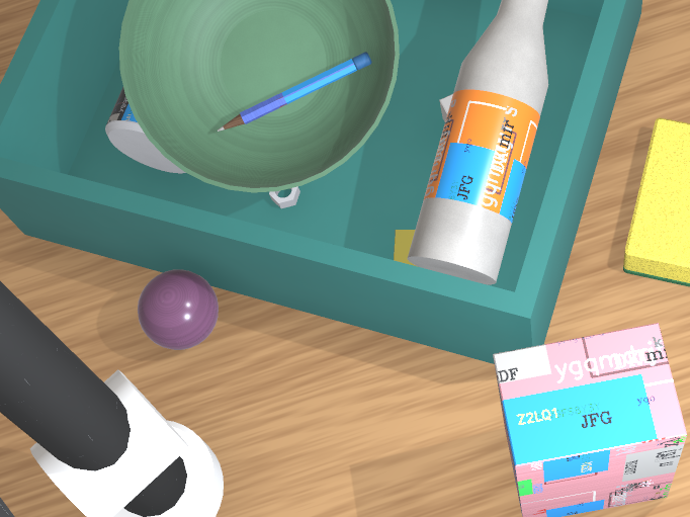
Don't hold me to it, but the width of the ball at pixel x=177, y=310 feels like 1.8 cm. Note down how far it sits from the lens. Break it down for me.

Real size ≈ 5.5 cm
Edges: (149, 338), (206, 281)
Size in pixels = √((206 - 149)² + (338 - 281)²) = 81 px
Focal length ≈ 1370 px
Distance = focal length · real size / size in pixels = 1370 · 5.5 / 81 = 93.0 cm
